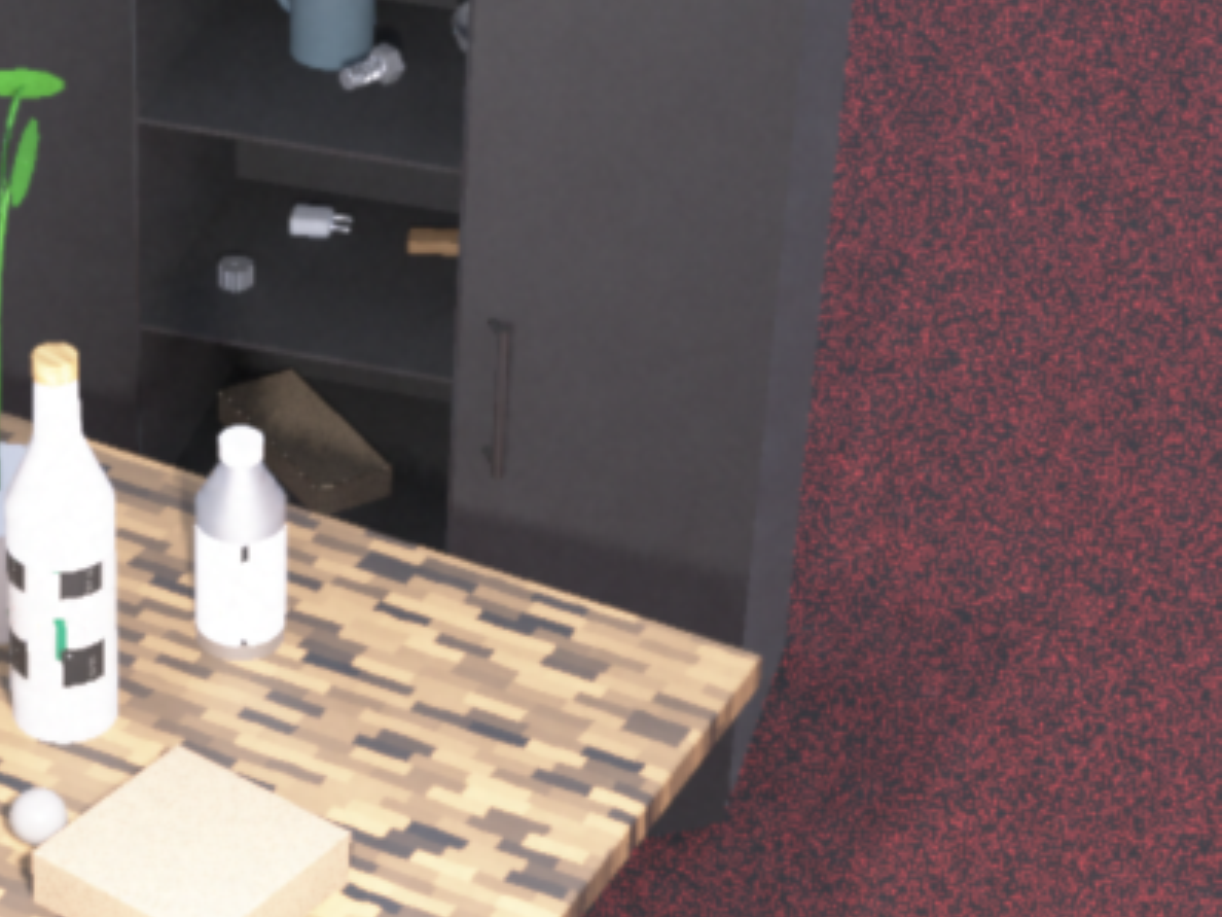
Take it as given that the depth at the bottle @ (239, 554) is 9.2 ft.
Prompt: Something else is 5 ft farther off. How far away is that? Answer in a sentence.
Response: Going by the figure you gave, it's 14.2 ft.

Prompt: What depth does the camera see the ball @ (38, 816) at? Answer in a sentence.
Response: The camera is separated from the ball @ (38, 816) by 8.8 ft.

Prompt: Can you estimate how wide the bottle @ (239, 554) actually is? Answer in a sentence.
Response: The bottle @ (239, 554) measures 0.2 ft across.

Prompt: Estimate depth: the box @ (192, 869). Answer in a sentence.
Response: Along the camera's viewing axis, the box @ (192, 869) is 8.5 ft out.

